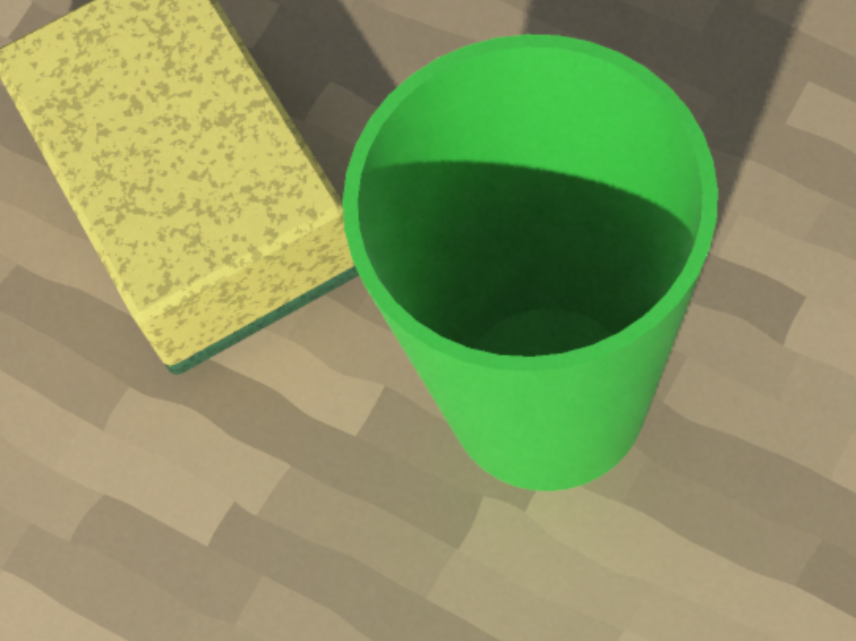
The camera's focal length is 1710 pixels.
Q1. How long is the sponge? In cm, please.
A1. 9.7

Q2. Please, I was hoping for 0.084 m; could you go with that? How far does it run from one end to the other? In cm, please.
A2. 9.7

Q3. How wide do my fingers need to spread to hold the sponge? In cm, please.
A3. 5.8

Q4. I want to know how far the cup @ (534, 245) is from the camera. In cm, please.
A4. 42.1

